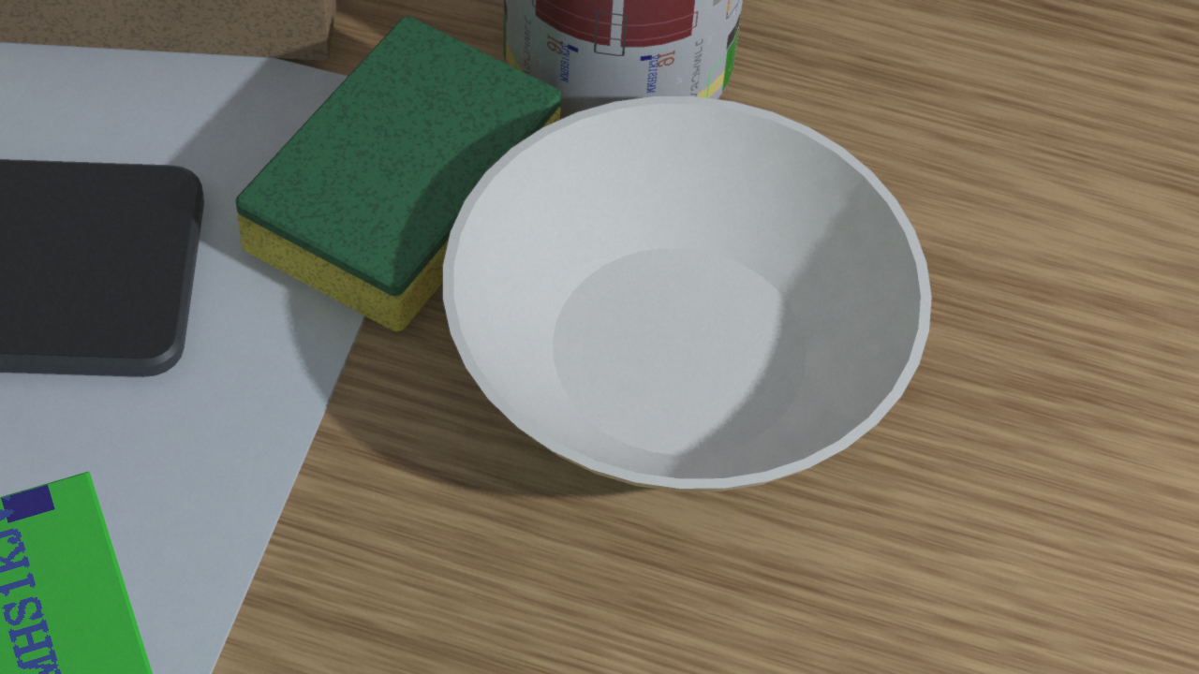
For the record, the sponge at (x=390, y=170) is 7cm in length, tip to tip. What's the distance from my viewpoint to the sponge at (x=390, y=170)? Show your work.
Real size ≈ 7.0 cm (from the question)
Edge pixels: (307, 284), (476, 49)
Size in the image = √((476 − 307)² + (284 − 49)²) = 289 px
Focal length ≈ 2390 px
Depth = focal length × real size ÷ size in the image = 2390 × 7.0 ÷ 289 = 57.9 cm
